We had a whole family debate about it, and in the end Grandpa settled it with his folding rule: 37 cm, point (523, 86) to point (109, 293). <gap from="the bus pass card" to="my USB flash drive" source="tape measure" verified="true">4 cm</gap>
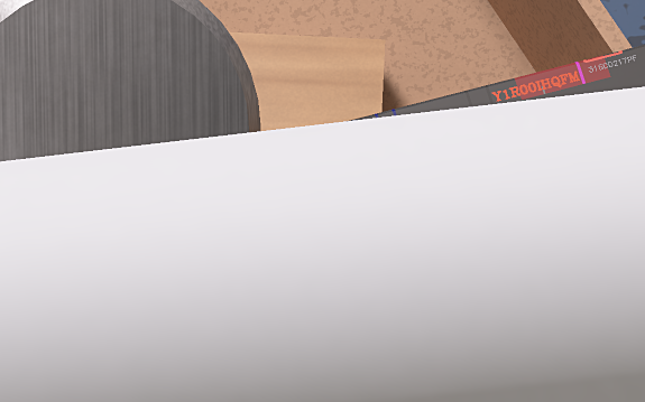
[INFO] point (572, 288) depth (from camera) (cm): 67
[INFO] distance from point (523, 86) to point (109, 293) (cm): 37
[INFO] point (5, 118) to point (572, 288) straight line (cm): 50
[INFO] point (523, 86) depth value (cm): 103
